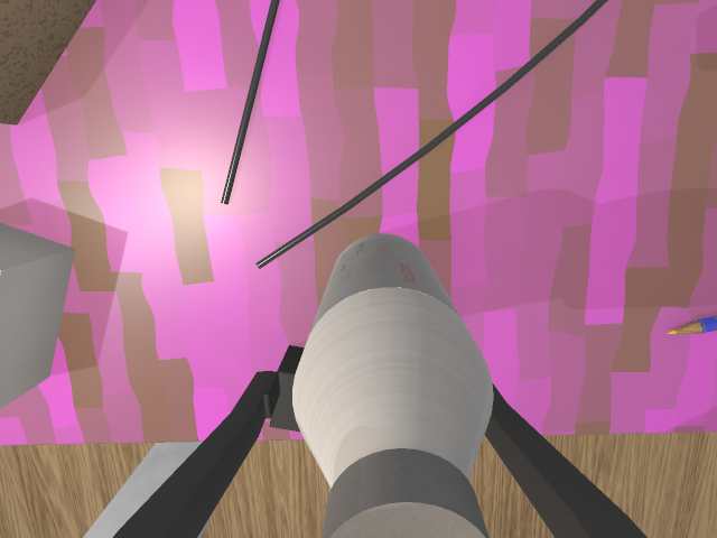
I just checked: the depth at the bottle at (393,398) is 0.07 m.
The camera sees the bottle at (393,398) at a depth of 0.07 m.
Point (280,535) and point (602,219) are 1.017 m apart.
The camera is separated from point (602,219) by 0.173 m.
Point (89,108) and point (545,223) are 0.19 m apart.
